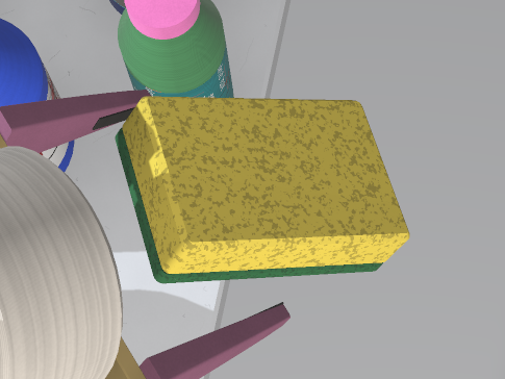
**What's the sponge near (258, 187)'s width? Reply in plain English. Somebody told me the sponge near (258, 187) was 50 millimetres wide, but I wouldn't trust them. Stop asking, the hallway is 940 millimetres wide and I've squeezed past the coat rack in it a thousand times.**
I'd put it at 66 millimetres.

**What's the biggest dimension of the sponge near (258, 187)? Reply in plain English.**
I'd say 98 millimetres.

